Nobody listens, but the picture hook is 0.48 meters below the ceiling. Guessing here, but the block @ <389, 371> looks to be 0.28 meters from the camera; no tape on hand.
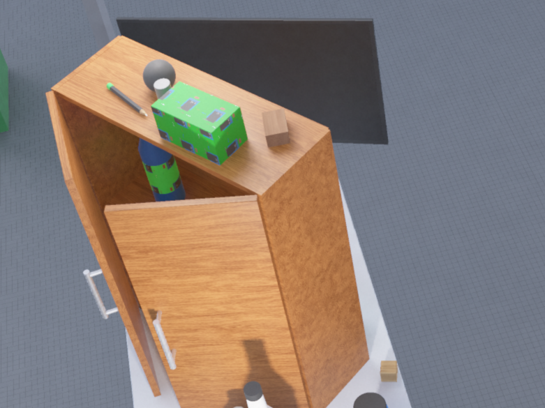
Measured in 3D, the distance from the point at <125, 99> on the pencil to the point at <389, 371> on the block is 0.74 meters.
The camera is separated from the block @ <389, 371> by 2.2 meters.
